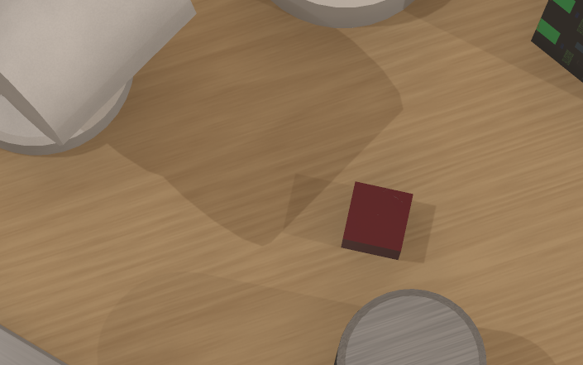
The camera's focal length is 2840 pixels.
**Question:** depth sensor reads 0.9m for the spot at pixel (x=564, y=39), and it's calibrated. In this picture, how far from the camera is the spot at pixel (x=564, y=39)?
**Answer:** 0.9m.

